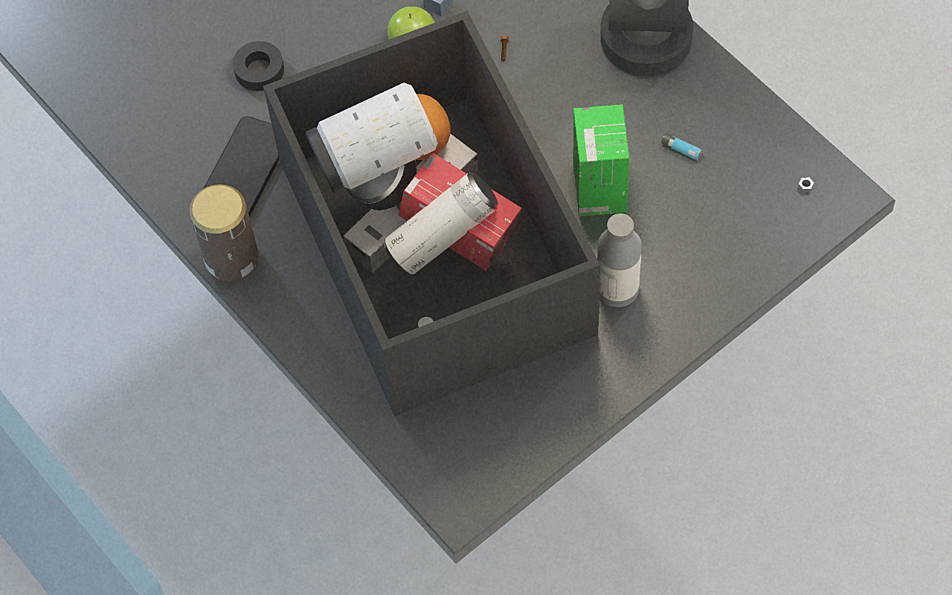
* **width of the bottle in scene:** 5 cm
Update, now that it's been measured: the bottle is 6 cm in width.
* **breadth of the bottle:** 6 cm
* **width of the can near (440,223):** 6 cm
